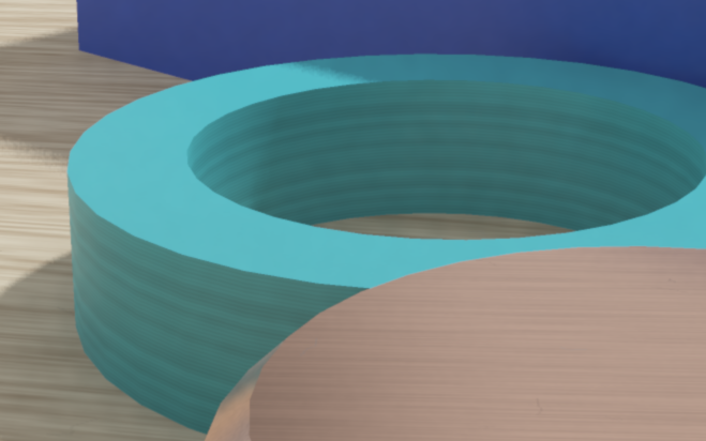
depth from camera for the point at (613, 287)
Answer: 17 cm
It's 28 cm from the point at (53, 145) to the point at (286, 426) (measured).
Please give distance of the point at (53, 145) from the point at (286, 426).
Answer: 28 cm
